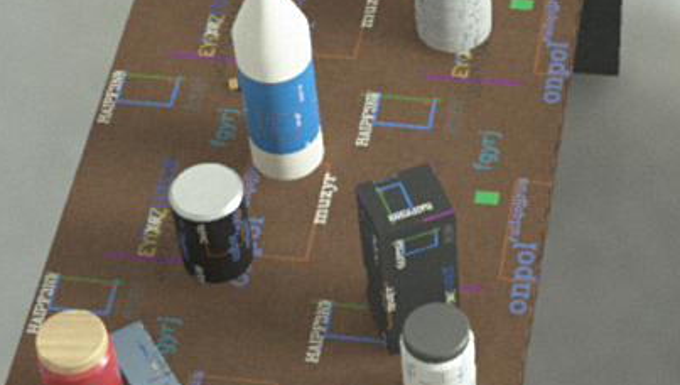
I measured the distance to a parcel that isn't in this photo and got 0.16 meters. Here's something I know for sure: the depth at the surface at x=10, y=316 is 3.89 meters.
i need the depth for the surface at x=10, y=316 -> It's 3.89 meters.
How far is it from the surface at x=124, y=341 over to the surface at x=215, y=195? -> It comes to 0.22 meters.
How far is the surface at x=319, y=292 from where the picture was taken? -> 2.78 meters from the camera.
